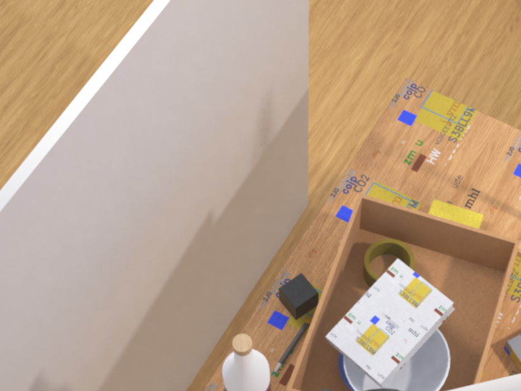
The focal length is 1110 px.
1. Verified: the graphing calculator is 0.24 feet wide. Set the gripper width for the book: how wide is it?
The span of the book from edge to edge is 0.4 feet.
